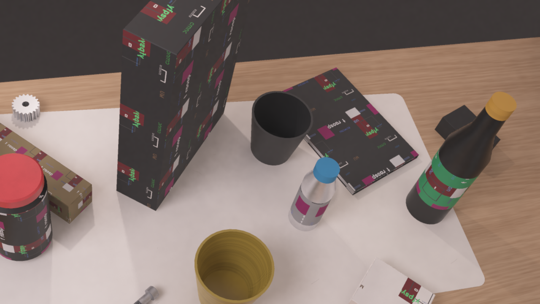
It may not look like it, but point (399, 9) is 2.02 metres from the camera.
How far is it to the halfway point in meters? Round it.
1.01

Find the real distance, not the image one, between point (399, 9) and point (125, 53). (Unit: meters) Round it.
1.6

